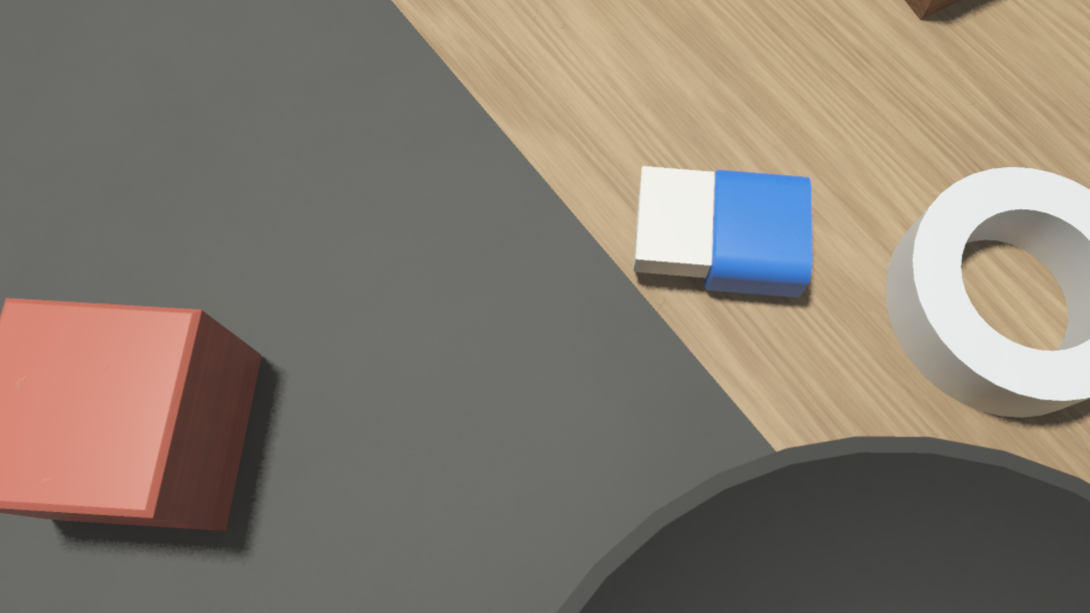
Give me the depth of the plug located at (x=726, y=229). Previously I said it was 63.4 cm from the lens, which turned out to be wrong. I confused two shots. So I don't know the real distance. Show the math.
True span ≈ 2.7 cm
Edge pixels: (720, 291), (729, 170)
Apparent span = sqrt((729 - 720)^2 + (291 - 170)^2) = 121 px
Focal length ≈ 900 px
Depth = focal length * true span / apparent span = 900 * 2.7 / 121 = 20.1 cm
